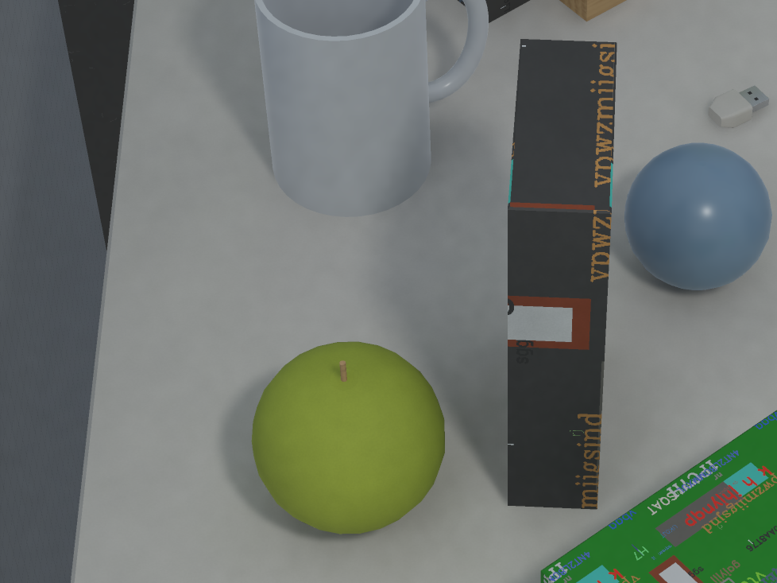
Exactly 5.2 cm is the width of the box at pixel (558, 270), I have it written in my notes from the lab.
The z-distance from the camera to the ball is 135.4 cm.
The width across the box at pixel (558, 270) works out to 5.2 cm.
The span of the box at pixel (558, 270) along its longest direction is 27.7 cm.
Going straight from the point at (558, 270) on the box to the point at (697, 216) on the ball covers 22.3 cm.
